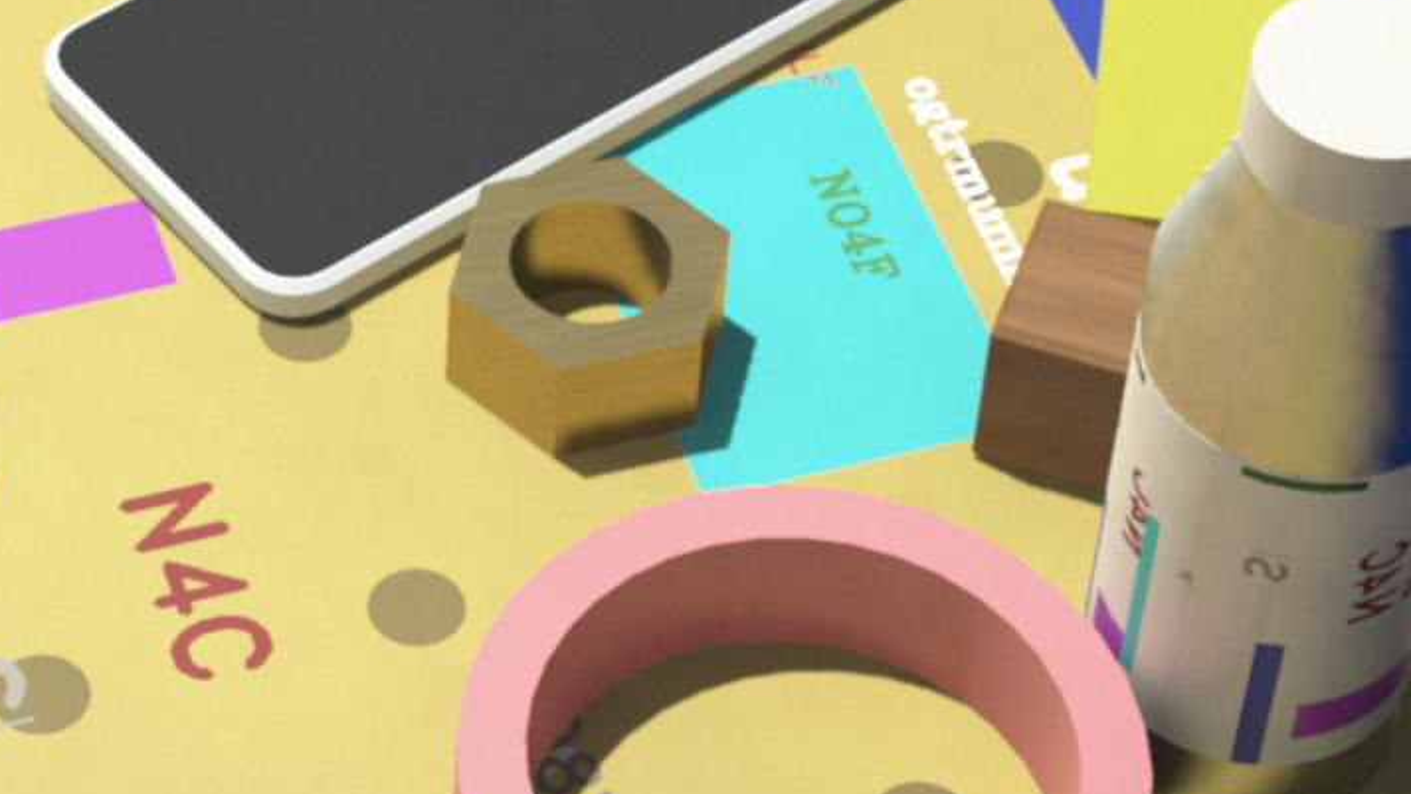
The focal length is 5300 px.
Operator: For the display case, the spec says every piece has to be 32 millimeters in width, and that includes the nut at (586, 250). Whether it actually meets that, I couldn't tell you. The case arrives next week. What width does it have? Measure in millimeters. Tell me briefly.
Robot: 40 millimeters wide.
